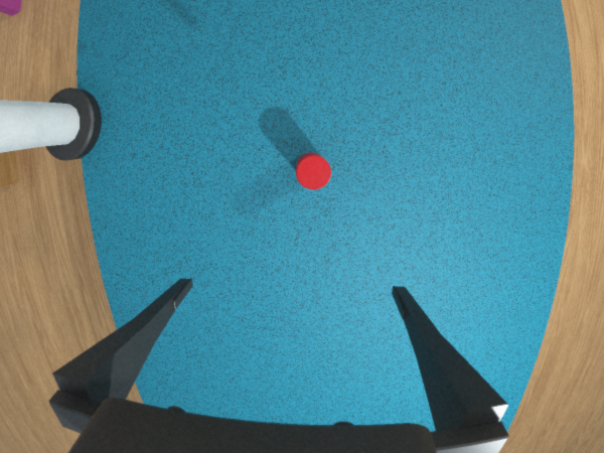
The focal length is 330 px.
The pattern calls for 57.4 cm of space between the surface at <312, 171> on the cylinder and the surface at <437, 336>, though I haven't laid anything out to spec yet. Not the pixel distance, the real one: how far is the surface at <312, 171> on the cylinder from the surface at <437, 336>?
Approximately 20.7 cm.
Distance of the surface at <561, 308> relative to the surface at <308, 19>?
Approximately 191.9 cm.
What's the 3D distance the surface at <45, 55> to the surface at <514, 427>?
Approximately 344.1 cm.
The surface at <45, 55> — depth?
Approximately 108 cm.
